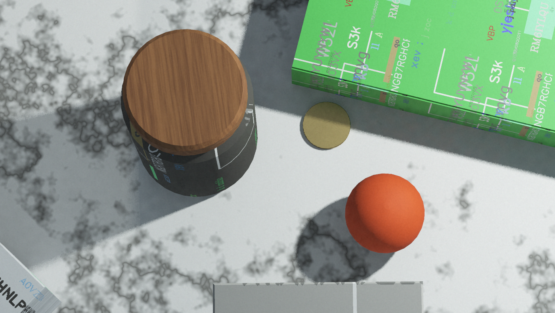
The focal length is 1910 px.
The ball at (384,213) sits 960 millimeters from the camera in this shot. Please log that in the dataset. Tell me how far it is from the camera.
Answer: 960 millimeters
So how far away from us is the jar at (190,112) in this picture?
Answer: 891 millimeters
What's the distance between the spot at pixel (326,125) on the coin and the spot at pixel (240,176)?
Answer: 54 millimeters
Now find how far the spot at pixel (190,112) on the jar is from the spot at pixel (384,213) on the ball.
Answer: 127 millimeters
